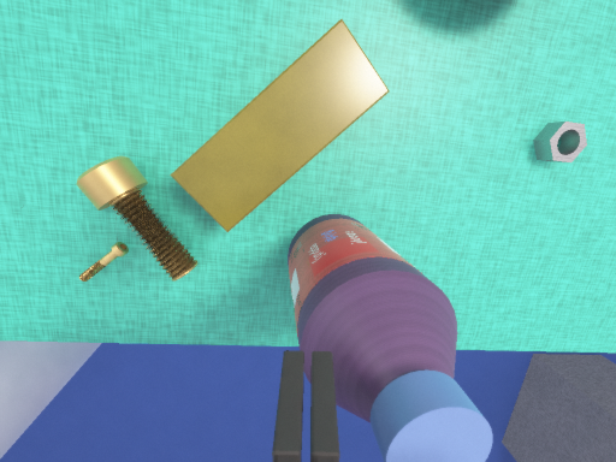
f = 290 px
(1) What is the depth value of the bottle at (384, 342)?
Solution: 96 millimetres
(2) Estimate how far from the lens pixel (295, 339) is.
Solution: 234 millimetres
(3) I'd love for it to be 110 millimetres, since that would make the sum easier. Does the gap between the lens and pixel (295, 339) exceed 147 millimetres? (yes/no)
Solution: Yes
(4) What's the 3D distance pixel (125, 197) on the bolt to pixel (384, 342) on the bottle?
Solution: 160 millimetres
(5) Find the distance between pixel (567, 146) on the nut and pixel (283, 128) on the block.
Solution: 208 millimetres
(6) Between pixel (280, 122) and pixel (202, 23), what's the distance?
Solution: 83 millimetres
